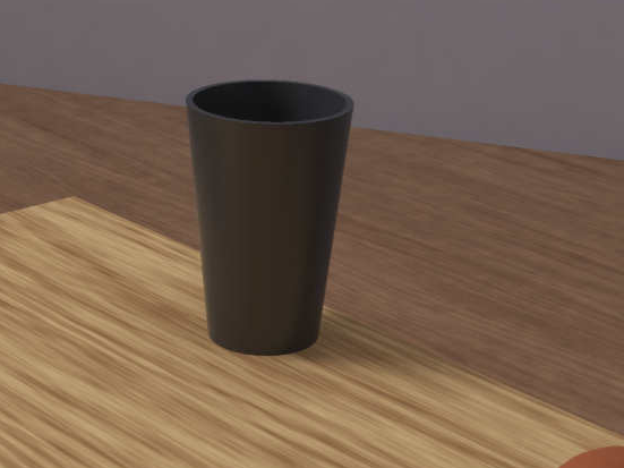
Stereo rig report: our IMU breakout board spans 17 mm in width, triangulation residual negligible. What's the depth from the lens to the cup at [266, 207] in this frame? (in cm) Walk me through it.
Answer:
Real span ≈ 6.0 cm
Edges: (197, 217), (335, 217)
Span in the image = 335 - 197 = 138 px
Focal length ≈ 1460 px
Depth = focal length × real span / span in the image = 1460 × 6.0 / 138 = 63.5 cm
